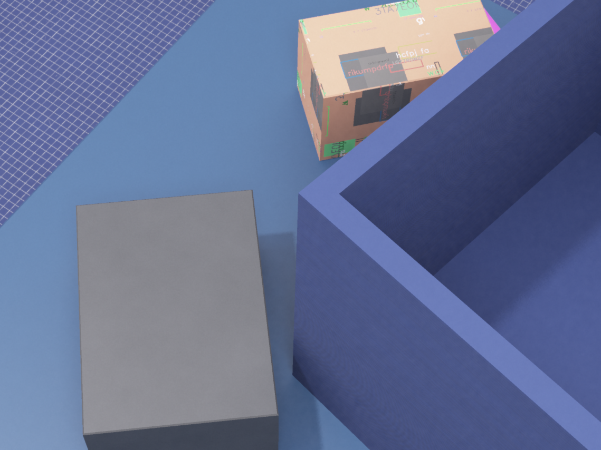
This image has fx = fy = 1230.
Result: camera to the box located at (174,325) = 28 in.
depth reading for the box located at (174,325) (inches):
28
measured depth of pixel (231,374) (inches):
27
